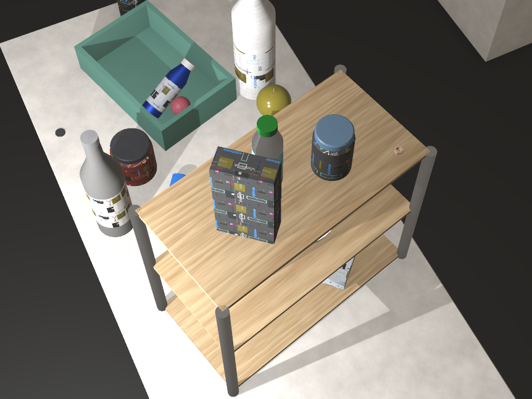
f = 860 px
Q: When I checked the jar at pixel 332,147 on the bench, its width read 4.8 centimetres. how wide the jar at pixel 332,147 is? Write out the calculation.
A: Real size = 4.8 cm (your figure)
So the width is 4.8 cm.
